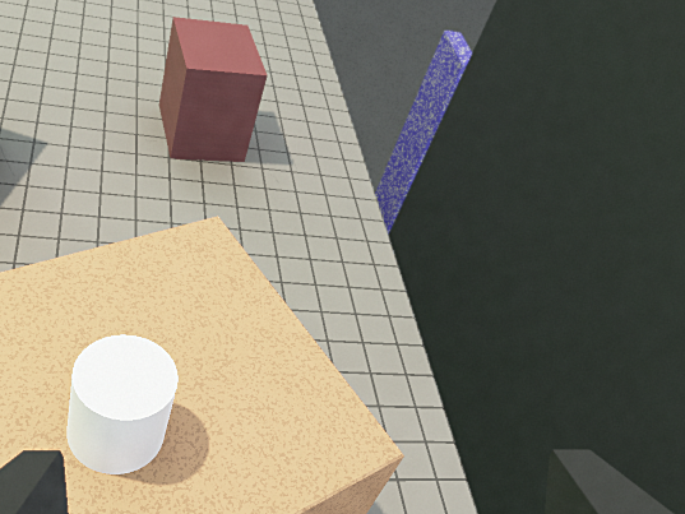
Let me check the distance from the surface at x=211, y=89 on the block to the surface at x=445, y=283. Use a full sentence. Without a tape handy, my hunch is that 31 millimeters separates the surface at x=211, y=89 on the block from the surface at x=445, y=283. The Euclidean distance from the surface at x=211, y=89 on the block to the surface at x=445, y=283 measures 780 millimeters.
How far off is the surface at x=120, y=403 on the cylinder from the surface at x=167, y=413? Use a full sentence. The surface at x=120, y=403 on the cylinder and the surface at x=167, y=413 are 15 millimeters apart.
